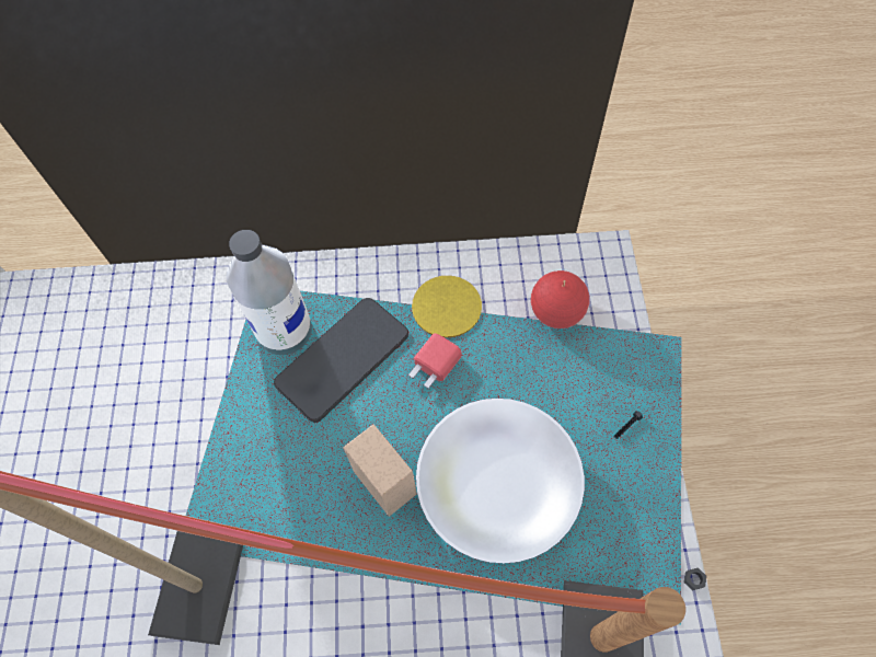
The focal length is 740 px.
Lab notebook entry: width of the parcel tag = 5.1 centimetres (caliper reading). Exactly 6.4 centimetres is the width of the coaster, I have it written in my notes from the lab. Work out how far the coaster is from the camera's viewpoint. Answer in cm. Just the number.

68.4

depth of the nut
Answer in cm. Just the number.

56.9

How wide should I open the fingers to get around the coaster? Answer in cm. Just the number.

6.4

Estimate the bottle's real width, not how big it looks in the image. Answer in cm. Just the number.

4.9

